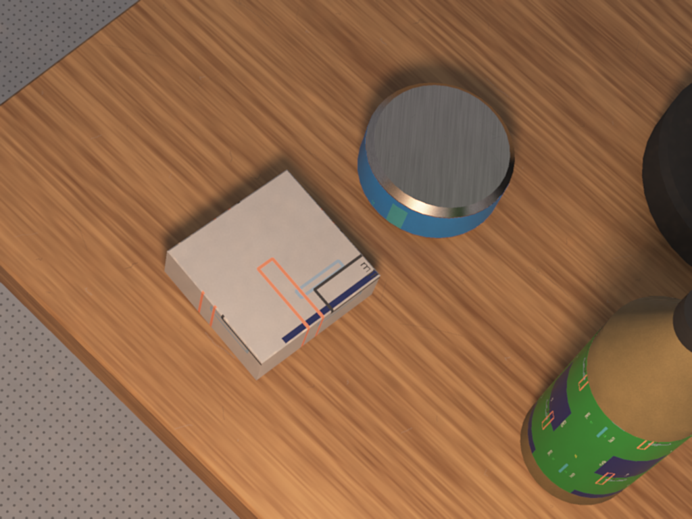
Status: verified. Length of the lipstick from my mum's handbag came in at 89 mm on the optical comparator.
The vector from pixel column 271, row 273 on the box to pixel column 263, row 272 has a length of 4 mm.
